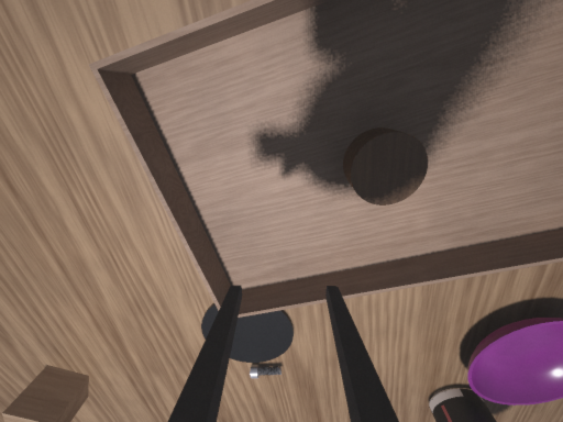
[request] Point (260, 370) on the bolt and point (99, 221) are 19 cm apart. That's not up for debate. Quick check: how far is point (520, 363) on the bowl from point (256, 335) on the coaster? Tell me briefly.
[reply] It comes to 23.3 cm.
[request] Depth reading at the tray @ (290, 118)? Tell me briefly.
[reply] It's 13.5 cm away.
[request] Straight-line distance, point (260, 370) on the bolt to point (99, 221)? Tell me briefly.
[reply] 19 cm, going by the figure you gave.
